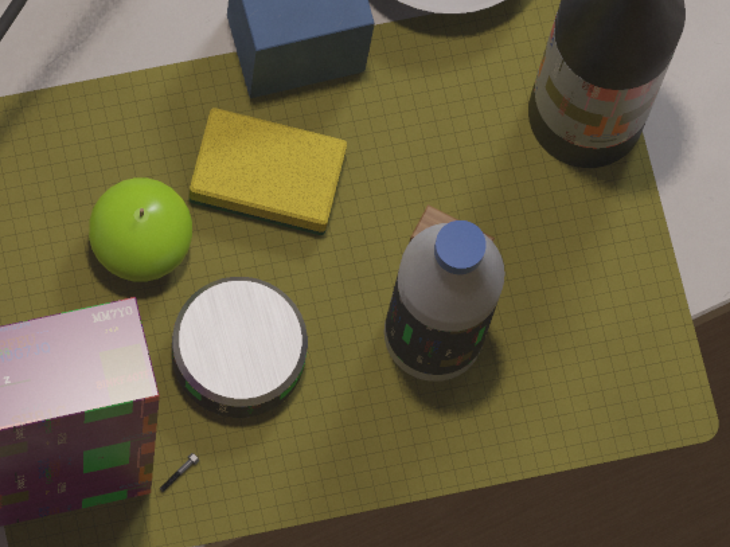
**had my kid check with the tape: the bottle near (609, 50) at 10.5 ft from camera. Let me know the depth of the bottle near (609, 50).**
According to the information above, 10.5 ft.

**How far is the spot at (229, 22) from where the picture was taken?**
It's 11.3 ft away.

